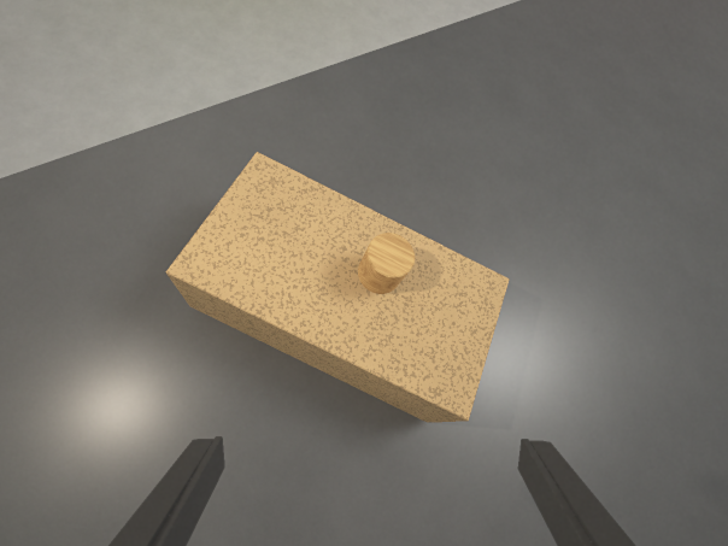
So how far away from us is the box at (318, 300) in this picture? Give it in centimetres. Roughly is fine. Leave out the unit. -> 29
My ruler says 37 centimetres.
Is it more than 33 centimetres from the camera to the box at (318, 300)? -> yes
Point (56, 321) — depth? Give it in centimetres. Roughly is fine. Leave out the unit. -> 42
